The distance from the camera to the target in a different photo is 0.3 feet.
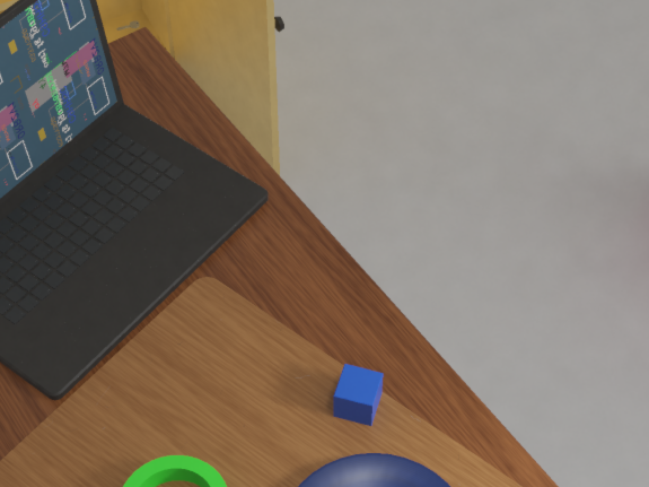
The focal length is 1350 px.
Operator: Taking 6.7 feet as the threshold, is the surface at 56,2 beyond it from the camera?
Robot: no
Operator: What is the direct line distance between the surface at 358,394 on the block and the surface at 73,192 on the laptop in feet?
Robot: 1.4 feet
